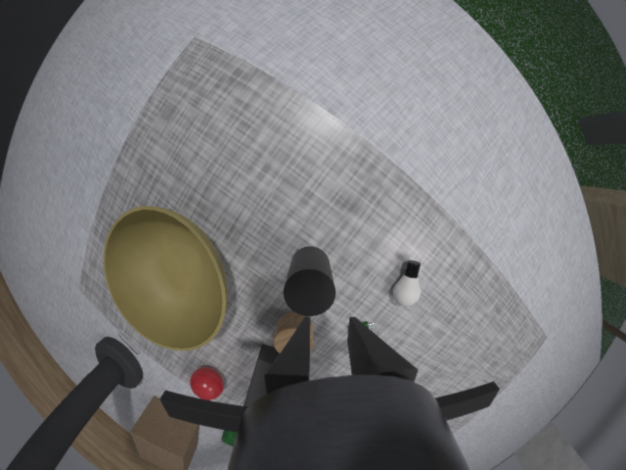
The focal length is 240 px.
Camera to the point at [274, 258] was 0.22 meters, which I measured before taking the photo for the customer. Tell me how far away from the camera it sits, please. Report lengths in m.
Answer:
0.22
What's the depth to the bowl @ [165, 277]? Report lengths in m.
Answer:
0.22
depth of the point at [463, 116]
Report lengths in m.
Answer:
0.192
